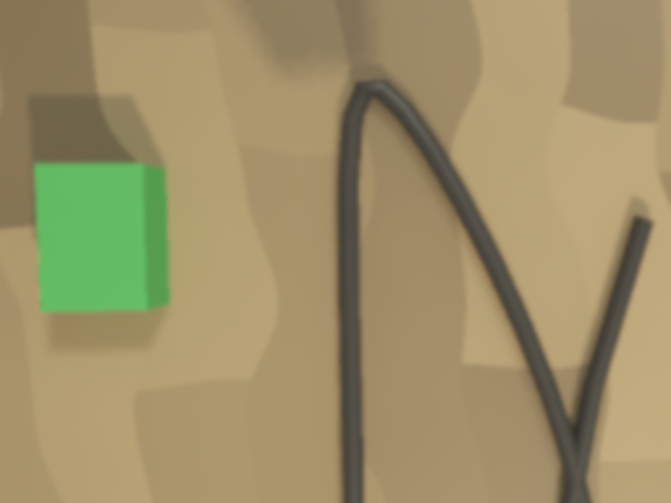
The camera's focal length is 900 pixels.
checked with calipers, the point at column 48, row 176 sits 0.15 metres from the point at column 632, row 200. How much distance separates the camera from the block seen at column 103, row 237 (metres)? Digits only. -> 0.241
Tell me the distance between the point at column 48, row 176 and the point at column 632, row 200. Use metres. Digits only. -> 0.15
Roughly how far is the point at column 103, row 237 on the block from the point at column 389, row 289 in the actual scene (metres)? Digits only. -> 0.073
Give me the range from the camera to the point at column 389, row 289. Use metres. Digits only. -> 0.25
